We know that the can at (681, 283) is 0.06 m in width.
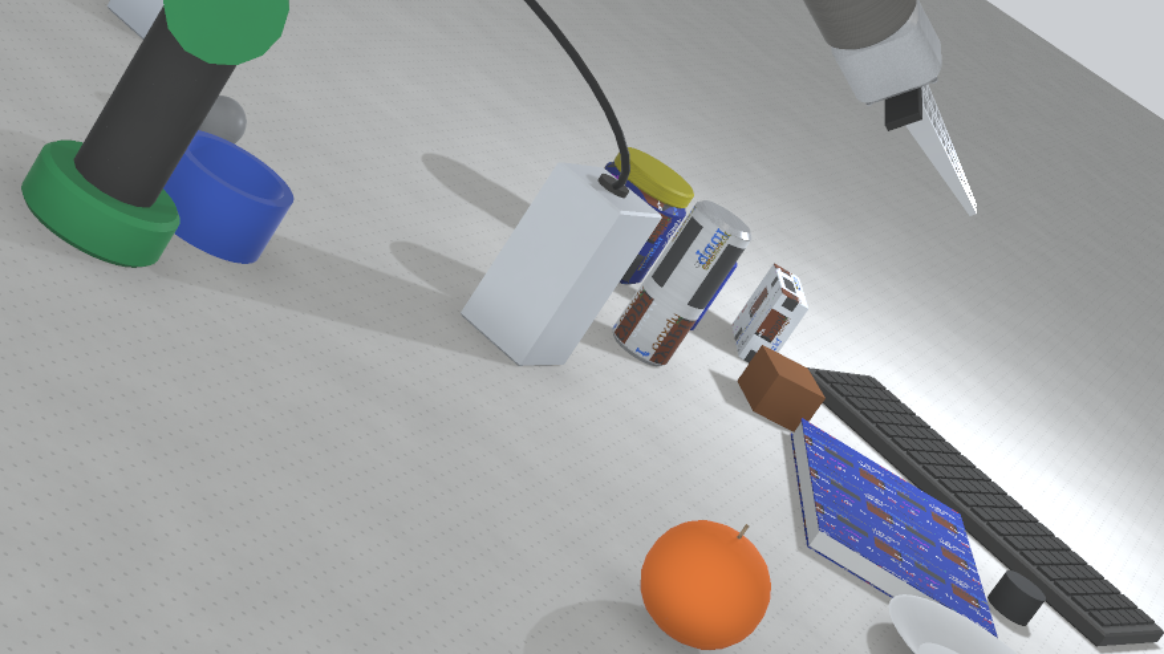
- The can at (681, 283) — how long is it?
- 0.17 m end to end.
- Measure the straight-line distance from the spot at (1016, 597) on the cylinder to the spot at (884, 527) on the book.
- I get 0.15 m.
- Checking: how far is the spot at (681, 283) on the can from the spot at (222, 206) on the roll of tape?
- Straight line: 0.55 m.
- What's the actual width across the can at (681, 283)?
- 0.06 m
